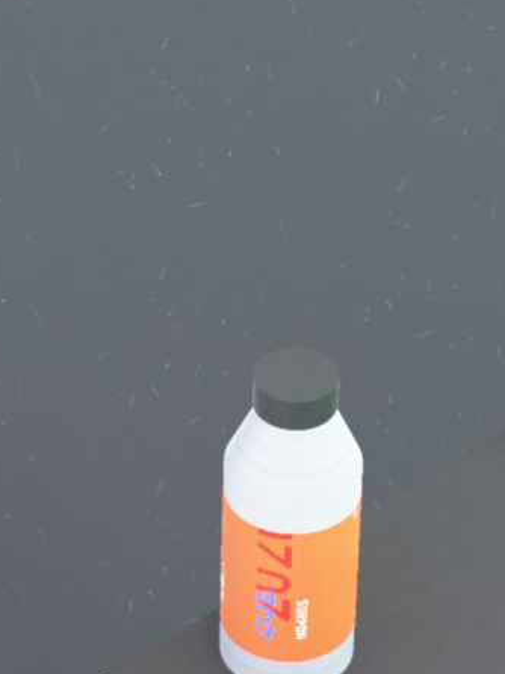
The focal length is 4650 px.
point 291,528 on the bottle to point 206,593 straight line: 0.54 m
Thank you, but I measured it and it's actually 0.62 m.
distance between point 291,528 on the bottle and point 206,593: 0.62 m
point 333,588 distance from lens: 1.88 m
